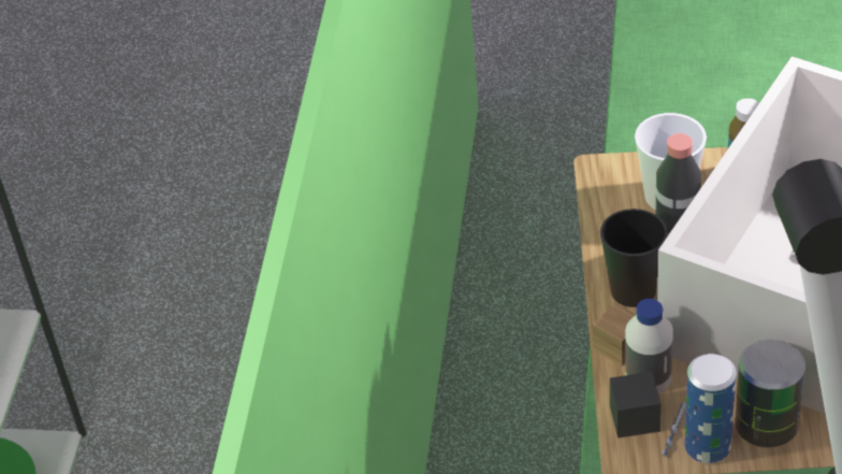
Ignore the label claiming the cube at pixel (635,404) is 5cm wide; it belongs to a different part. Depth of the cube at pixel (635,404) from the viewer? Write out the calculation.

True size ≈ 5.7 cm
Edges: (610, 408), (659, 401)
Size in the image = √((659 − 610)² + (408 − 401)²) = 49 px
Focal length ≈ 1880 px
Depth = focal length × true size ÷ size in the image = 1880 × 5.7 ÷ 49 = 218.7 cm
